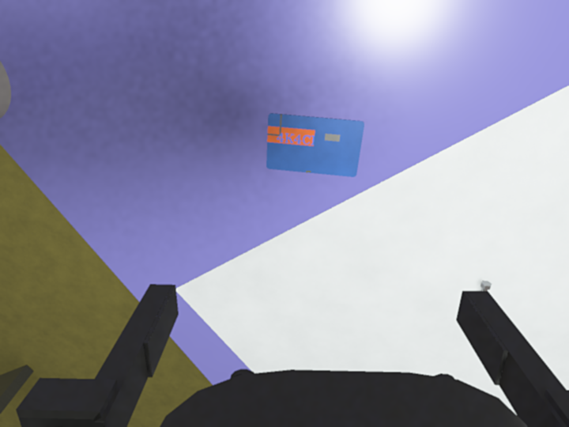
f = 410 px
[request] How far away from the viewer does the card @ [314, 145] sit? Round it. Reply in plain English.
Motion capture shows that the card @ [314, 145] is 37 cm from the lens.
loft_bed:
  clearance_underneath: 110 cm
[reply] It's 37 cm.
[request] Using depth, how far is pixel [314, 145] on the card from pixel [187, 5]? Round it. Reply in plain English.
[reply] I get 15 cm.
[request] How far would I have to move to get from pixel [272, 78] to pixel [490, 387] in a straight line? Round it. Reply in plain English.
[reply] I get 44 cm.
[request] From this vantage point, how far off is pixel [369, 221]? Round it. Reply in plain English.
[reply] 40 cm.
